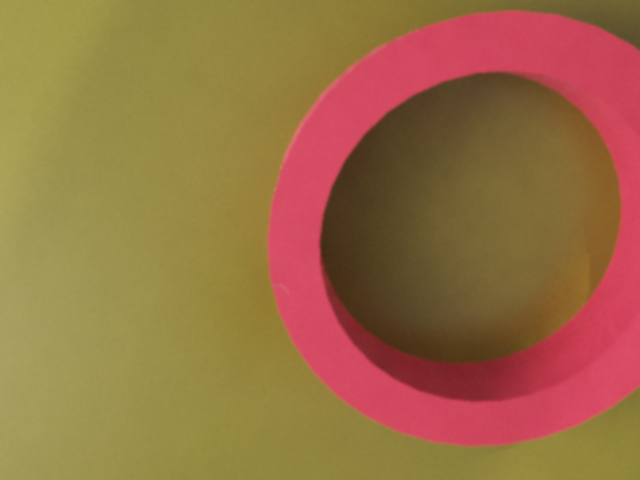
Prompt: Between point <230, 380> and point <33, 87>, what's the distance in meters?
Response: 0.092

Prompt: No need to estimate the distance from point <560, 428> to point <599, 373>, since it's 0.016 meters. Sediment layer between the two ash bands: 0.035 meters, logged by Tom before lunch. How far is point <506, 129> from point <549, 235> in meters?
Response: 0.029

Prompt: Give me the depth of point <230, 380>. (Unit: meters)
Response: 0.199

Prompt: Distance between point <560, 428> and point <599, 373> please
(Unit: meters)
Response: 0.016

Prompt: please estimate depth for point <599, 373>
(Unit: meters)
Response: 0.174

